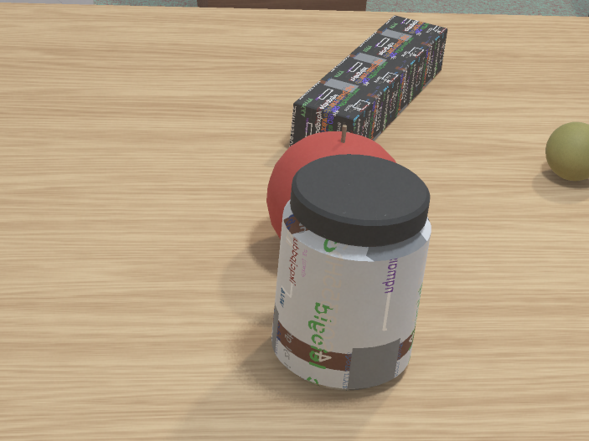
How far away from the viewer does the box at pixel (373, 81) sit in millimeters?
roughly 889mm
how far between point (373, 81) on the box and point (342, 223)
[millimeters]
roughly 307mm
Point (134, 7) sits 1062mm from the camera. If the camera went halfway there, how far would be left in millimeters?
531mm
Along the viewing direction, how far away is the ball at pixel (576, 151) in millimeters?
roughly 841mm
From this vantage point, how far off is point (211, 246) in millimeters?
roughly 760mm
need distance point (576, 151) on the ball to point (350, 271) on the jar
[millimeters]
roughly 289mm
